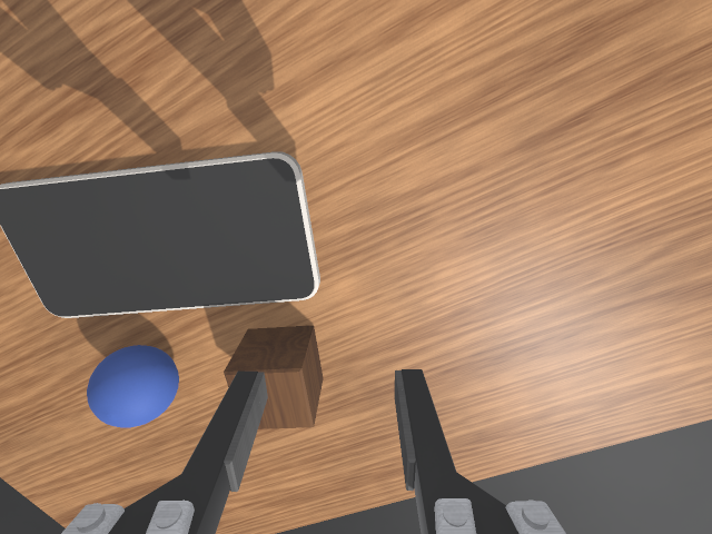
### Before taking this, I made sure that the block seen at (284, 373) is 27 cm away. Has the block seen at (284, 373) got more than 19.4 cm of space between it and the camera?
Yes.

